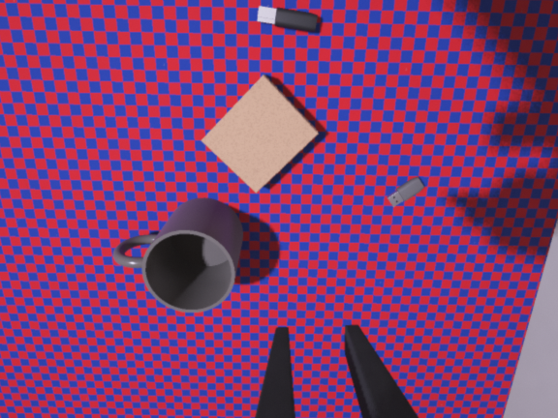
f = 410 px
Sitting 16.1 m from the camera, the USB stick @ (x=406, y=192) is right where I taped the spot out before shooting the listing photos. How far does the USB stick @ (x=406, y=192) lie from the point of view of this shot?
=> About 16.1 inches, going by the photo. Is 16.1 m a typo?
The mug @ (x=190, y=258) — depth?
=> The mug @ (x=190, y=258) sits about 17.2 inches away.
